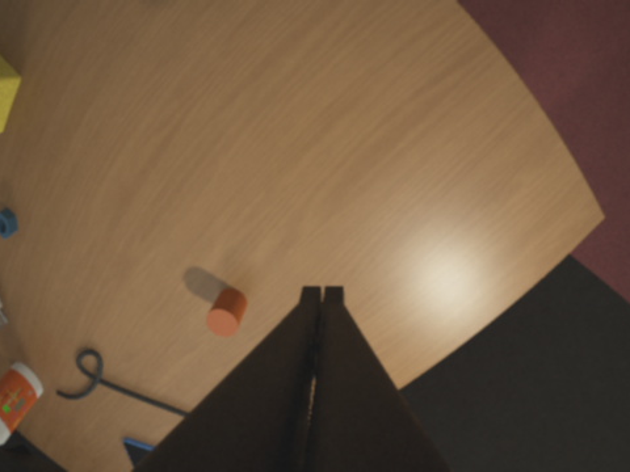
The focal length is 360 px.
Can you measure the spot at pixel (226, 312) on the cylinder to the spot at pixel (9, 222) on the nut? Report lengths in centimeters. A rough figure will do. Around 25 centimetres.
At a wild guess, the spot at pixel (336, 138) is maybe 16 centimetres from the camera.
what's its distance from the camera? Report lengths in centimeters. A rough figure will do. Around 23 centimetres.
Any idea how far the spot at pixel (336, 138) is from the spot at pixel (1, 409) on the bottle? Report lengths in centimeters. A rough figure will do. Around 49 centimetres.
